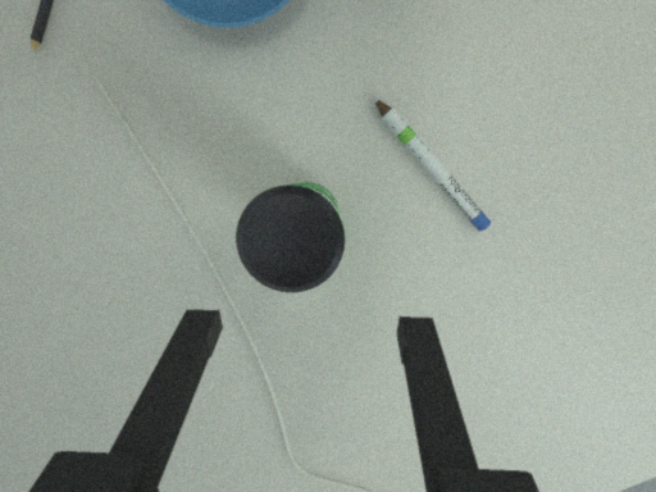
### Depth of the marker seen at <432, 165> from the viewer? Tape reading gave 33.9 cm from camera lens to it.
33.9 cm

